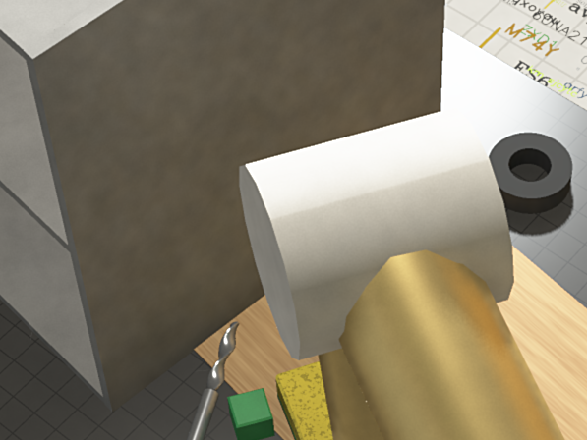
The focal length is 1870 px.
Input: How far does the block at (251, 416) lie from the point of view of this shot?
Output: 126 cm
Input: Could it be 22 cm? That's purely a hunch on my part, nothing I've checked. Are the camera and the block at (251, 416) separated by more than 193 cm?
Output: nope
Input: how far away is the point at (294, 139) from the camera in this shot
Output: 125 cm
